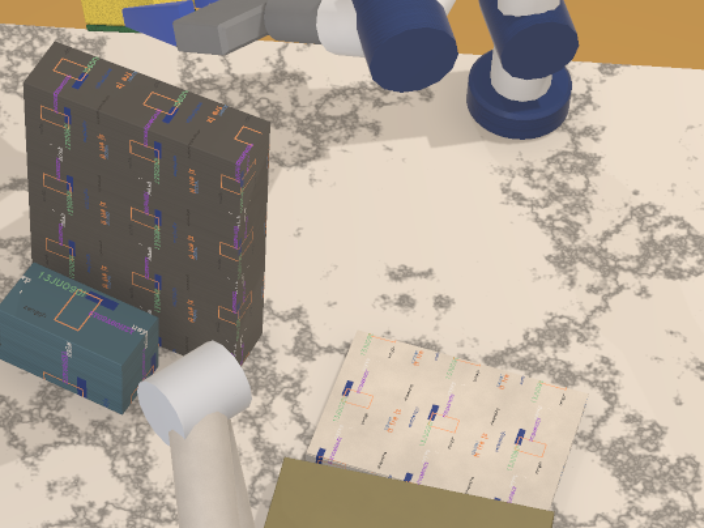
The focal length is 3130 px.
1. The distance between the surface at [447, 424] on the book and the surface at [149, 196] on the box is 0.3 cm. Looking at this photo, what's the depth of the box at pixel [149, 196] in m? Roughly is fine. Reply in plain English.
2.7 m from the camera.
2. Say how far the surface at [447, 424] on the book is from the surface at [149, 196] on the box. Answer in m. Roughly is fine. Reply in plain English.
About 0.3 m, going by the photo. Is 0.3 cm a typo?
